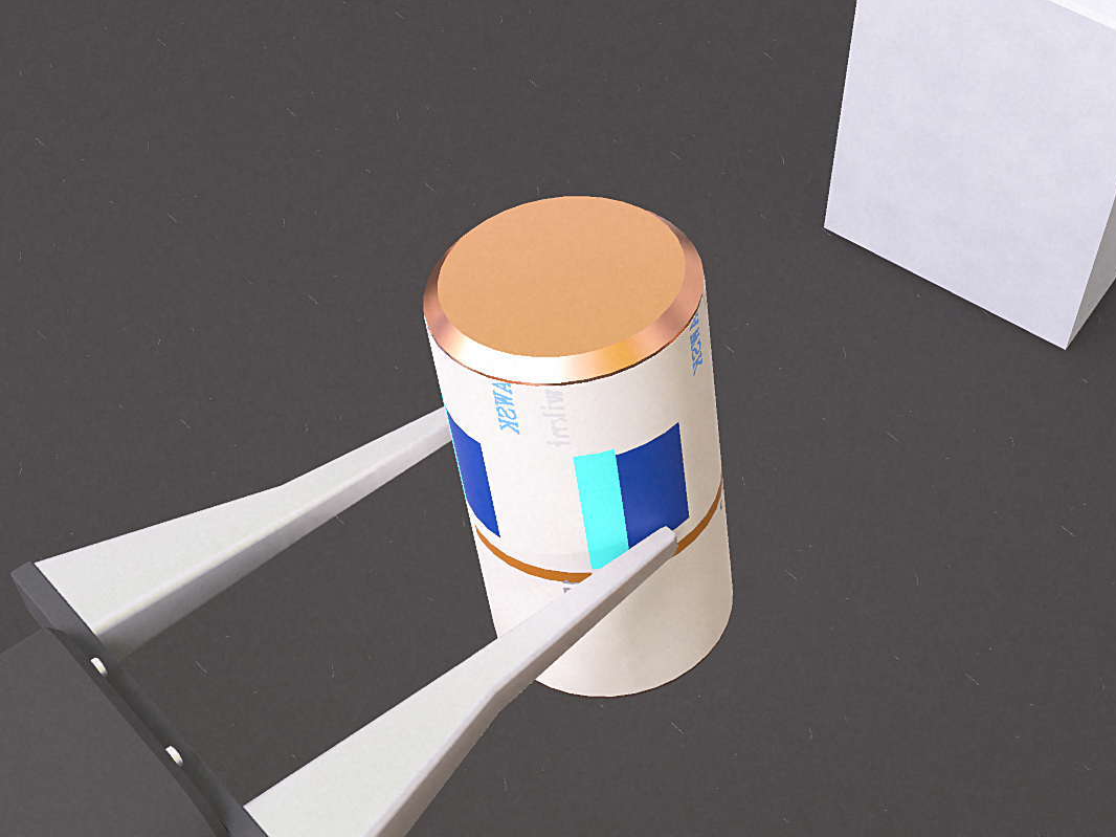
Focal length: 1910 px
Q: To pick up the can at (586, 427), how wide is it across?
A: It's about 6.3 cm across.
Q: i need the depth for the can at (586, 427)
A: Somewhere near 43.2 cm.
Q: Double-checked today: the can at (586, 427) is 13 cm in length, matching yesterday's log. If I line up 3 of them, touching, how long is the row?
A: Going by the figure you gave, it's 39 cm.
